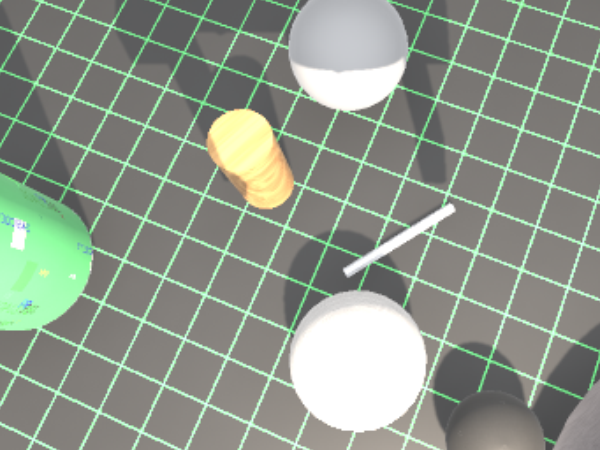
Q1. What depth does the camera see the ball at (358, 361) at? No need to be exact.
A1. 21 cm.

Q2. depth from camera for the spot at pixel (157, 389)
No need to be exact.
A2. 27 cm.

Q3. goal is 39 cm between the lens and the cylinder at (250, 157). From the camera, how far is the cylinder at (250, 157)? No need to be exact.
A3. 23 cm.

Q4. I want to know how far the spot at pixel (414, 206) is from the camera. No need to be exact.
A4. 27 cm.

